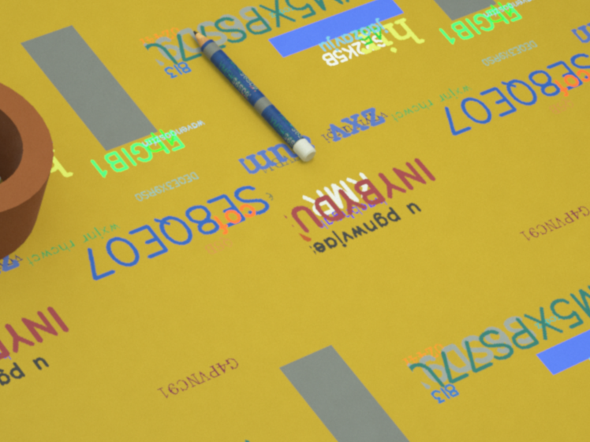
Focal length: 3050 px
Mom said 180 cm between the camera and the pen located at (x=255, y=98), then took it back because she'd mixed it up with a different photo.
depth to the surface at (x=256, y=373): 176 cm.
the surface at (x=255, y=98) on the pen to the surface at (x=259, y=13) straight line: 8 cm.
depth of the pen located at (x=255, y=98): 189 cm.
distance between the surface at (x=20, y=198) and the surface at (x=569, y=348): 35 cm.
